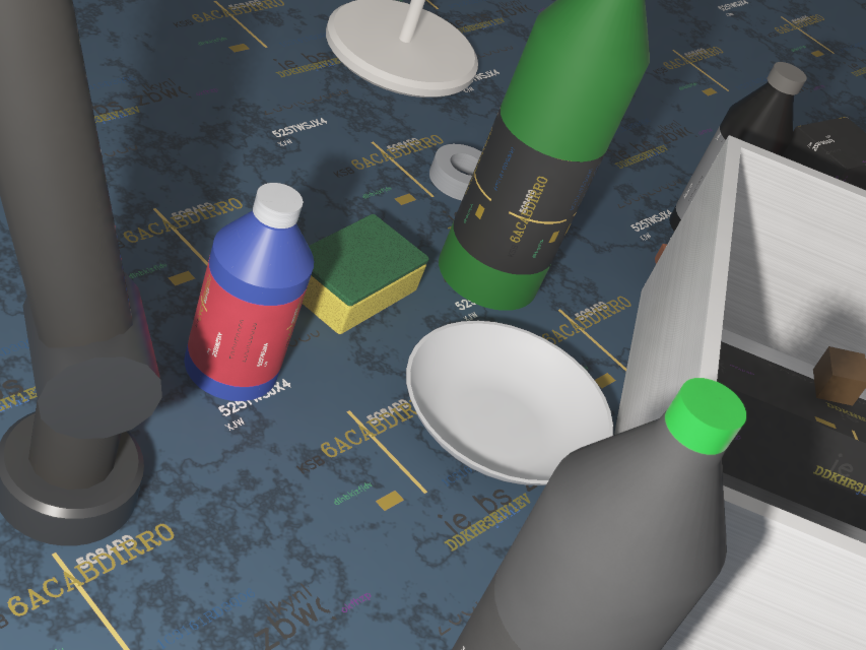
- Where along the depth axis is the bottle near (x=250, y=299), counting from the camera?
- 835mm.
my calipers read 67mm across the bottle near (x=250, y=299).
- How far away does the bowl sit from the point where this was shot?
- 972mm.
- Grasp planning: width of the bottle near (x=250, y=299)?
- 67mm.
